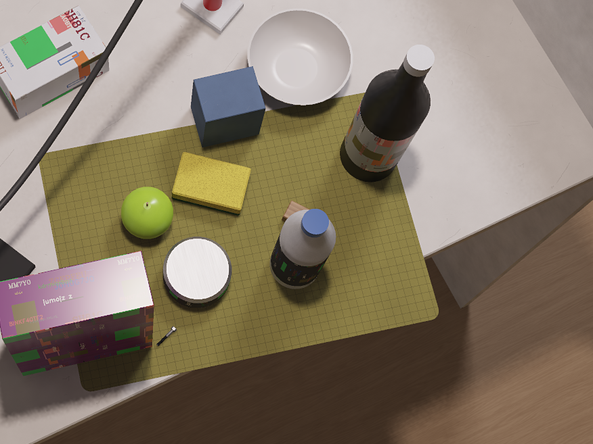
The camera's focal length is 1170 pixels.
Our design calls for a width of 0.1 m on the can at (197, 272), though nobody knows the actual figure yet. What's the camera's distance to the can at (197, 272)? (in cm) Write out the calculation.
True span ≈ 8.4 cm
Edges: (162, 272), (231, 272)
Span in pixels = 231 − 162 = 69 px
Distance = focal length × true span / span in pixels = 1170 × 8.4 / 69 = 142.4 cm
